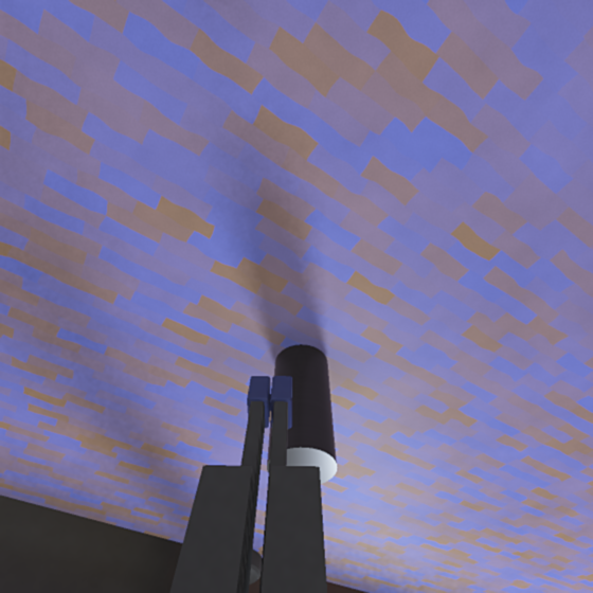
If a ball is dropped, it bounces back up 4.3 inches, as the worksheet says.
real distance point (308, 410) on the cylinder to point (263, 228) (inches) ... 4.6
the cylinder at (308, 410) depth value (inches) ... 8.9
